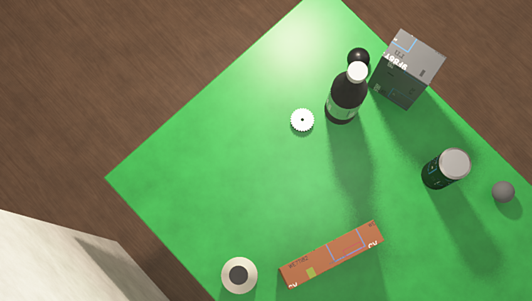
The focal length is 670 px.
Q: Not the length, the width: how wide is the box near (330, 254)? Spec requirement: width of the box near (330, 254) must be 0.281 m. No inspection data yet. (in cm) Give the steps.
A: Distance from the camera ≈ 110.2 cm
Endpoints: (325, 244), (336, 265)
Apparent size = √((336 − 325)² + (265 − 244)²) = 24 px
Real size = distance from the camera × apparent size / focal length = 110.2 × 24 / 670 = 3.9 cm
